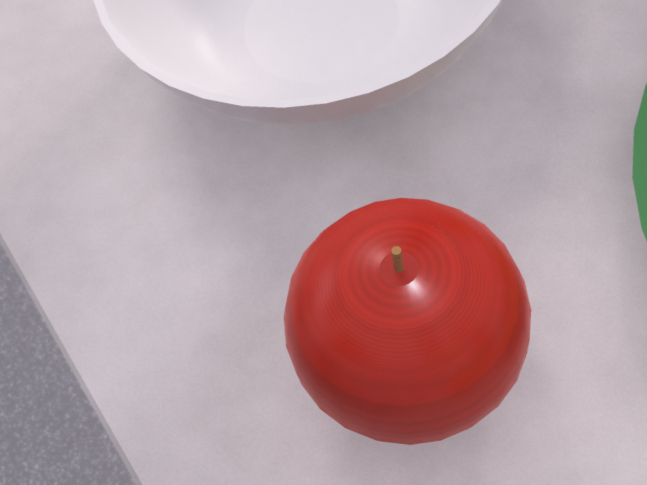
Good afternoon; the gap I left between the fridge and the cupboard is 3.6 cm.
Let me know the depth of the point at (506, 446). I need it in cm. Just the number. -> 27
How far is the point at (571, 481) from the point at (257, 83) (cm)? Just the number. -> 19
